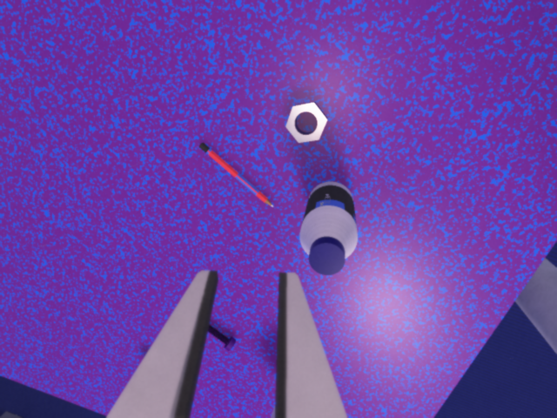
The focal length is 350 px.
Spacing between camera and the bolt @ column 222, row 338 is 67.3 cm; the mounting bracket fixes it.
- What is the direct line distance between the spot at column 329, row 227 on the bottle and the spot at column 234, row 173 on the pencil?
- ~21.5 cm
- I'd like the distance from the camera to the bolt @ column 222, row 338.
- 67.3 cm
